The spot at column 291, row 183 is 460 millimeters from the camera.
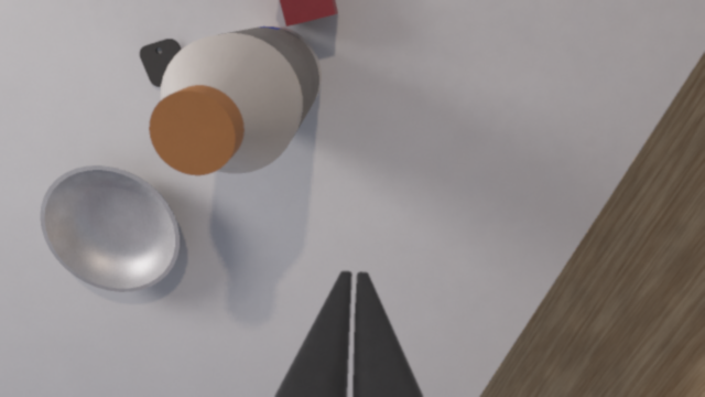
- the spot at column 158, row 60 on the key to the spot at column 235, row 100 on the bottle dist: 215 millimeters
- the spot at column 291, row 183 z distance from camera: 460 millimeters
